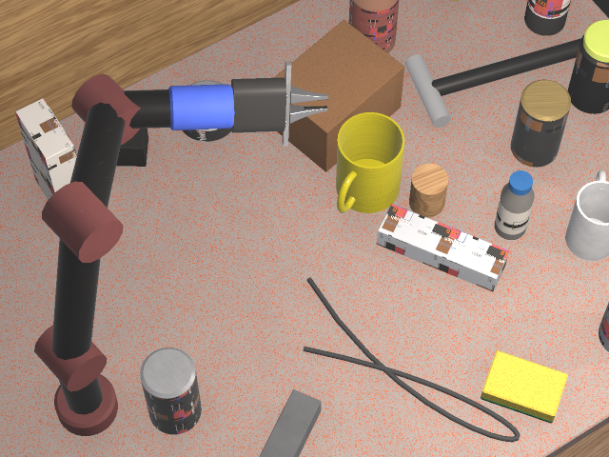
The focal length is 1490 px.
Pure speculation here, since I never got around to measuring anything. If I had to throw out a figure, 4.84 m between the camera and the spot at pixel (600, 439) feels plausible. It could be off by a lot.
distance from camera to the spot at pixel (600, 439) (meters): 2.79
